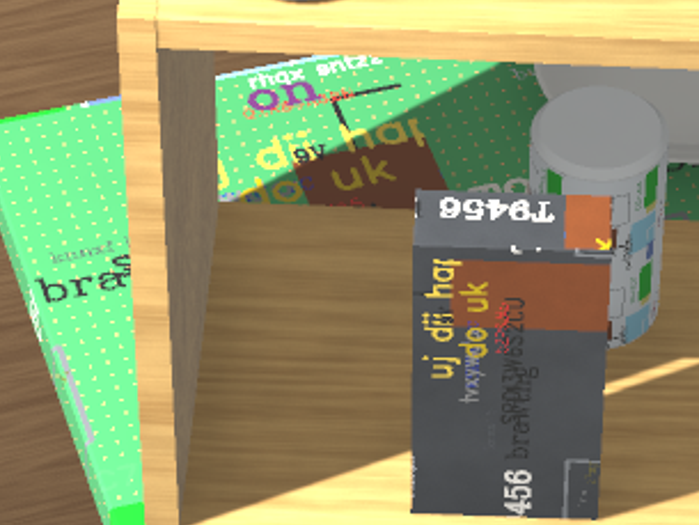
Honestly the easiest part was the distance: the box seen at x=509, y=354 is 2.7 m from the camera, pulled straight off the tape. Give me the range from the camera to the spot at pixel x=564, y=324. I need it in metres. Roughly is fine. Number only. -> 2.7
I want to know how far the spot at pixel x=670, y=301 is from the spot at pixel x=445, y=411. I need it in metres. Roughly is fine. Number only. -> 0.3
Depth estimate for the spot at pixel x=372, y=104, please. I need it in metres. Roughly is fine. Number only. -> 3.1
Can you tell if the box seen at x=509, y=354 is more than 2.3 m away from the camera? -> yep
